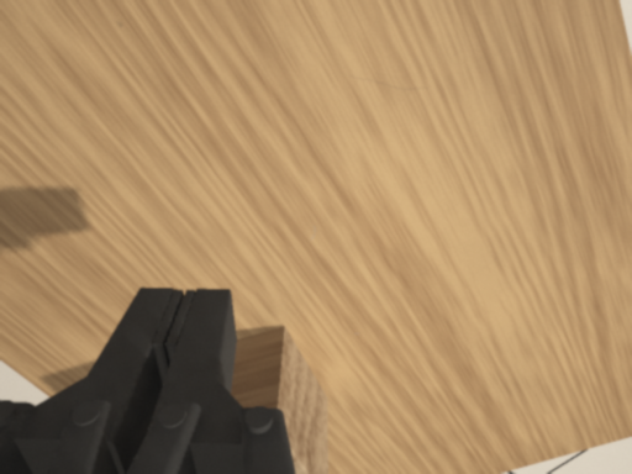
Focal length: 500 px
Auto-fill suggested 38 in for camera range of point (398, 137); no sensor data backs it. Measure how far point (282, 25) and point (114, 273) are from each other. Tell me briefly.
I'd say 4.6 in.

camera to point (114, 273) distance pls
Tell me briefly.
It's 7.8 in away.

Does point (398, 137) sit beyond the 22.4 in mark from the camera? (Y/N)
N

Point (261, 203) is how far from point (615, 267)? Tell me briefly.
Just about 5.5 in.

